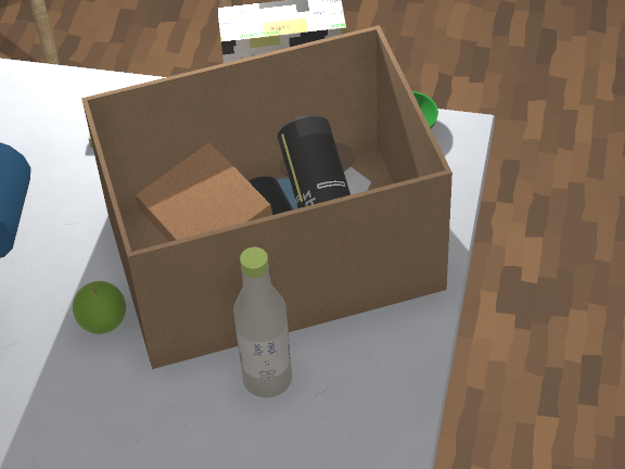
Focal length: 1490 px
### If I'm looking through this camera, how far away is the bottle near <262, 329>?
5.5 ft.

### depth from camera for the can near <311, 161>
5.8 ft.

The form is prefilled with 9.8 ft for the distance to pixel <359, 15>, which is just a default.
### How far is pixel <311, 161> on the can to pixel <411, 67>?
4.3 ft.

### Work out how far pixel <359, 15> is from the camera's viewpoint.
10.4 ft.

